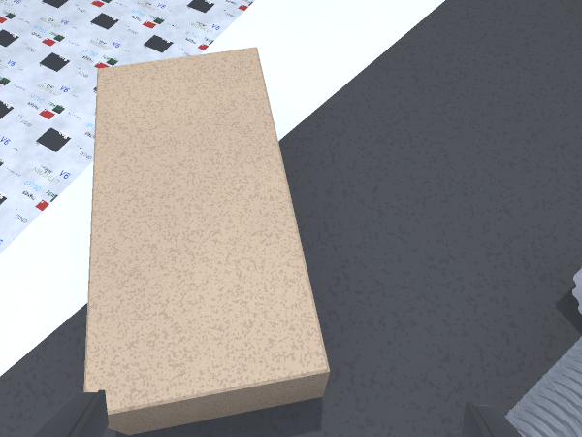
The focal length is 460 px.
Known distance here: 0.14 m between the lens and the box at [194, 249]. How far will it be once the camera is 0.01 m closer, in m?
0.13 m
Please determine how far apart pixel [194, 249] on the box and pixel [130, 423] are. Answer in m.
0.053 m
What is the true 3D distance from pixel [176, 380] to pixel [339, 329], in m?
0.067 m
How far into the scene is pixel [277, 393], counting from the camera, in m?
0.135 m
